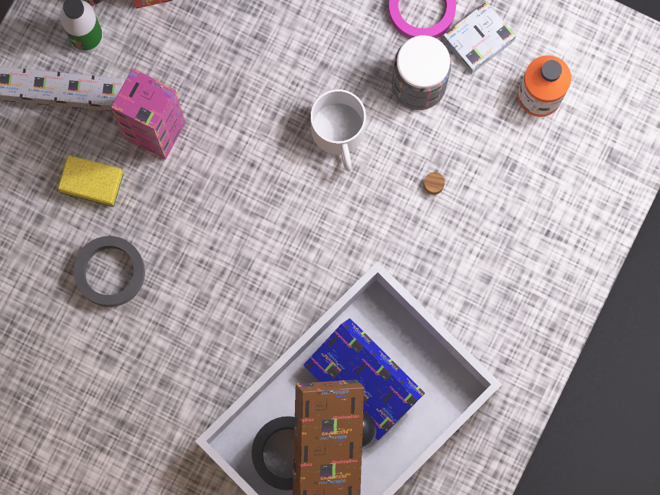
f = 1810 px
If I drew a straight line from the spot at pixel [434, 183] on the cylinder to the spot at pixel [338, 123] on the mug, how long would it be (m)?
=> 0.2 m
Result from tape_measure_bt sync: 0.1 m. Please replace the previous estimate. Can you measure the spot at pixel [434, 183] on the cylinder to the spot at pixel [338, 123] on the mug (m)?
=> 0.1 m
